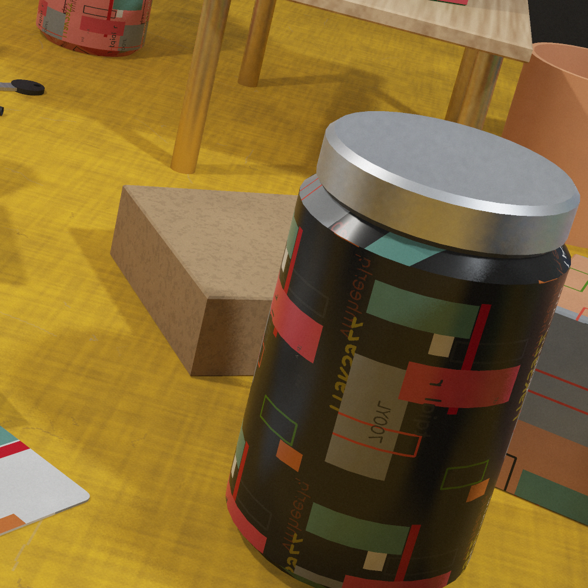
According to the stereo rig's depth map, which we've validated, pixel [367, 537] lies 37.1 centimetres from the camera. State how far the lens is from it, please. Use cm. 37.1 centimetres
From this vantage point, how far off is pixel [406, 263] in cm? About 33.9 centimetres
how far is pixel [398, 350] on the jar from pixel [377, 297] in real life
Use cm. About 1.5 centimetres
